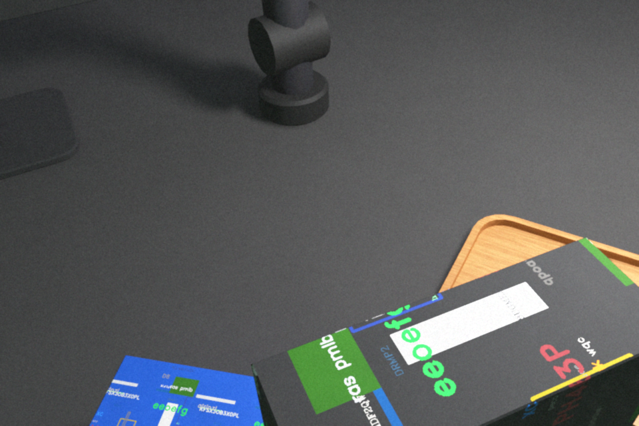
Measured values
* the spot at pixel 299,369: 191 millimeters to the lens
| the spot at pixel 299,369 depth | 191 millimeters |
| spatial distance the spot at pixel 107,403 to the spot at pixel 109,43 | 523 millimeters |
